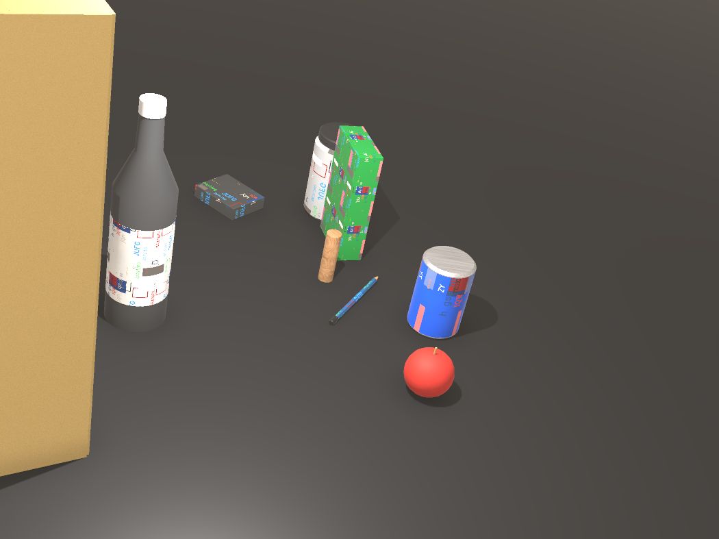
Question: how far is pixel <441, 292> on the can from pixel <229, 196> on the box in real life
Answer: Approximately 40cm.

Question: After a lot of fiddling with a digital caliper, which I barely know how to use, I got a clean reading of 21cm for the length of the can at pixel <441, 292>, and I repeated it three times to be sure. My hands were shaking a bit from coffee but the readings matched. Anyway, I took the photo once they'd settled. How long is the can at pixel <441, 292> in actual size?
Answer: 21cm.

